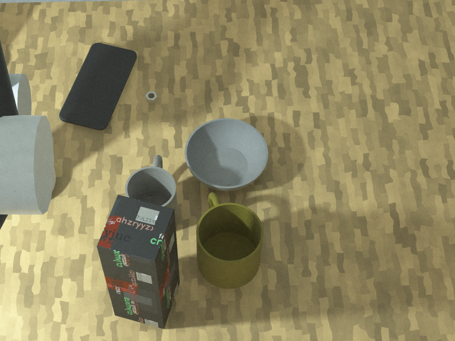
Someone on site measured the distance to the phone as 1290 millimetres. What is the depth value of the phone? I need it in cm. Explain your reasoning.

Distance from the camera ≈ 129.0 cm (from the question)
No estimate is needed, so the answer is 129.0 cm.
